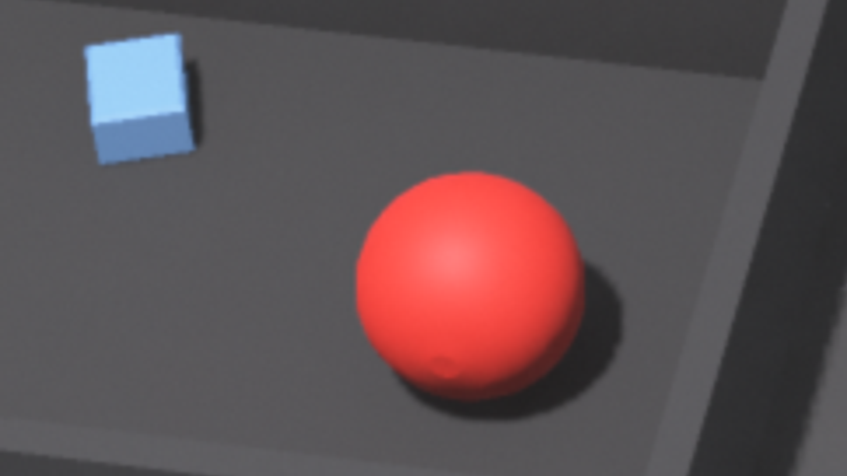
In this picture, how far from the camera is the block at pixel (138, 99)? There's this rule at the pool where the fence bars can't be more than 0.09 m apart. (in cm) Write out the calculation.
True size ≈ 3.1 cm
Edges: (93, 105), (186, 92)
Size in pixels = √((186 - 93)² + (105 - 92)²) = 94 px
Focal length ≈ 6640 px
Depth = focal length × true size / size in pixels = 6640 × 3.1 / 94 = 219.0 cm
